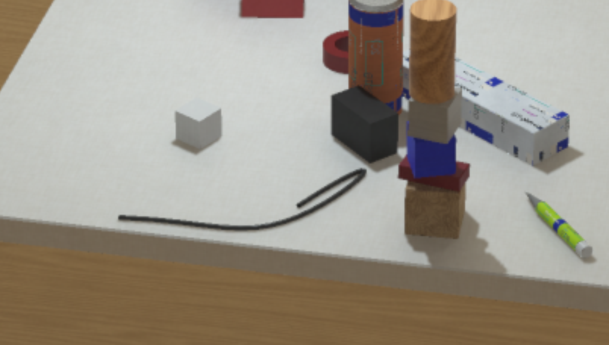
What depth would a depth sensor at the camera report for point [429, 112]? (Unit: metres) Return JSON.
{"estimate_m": 2.48}
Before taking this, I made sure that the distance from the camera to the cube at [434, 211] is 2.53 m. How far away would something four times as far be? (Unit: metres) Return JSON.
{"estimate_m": 10.12}
